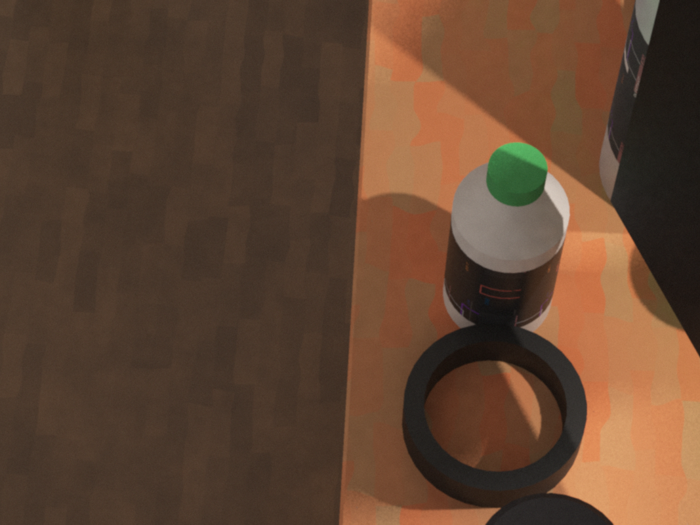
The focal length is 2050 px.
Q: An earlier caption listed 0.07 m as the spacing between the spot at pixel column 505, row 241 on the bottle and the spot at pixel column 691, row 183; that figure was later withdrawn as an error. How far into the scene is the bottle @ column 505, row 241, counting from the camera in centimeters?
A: 104.5
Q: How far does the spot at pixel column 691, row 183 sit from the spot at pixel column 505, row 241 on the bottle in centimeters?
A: 16.2
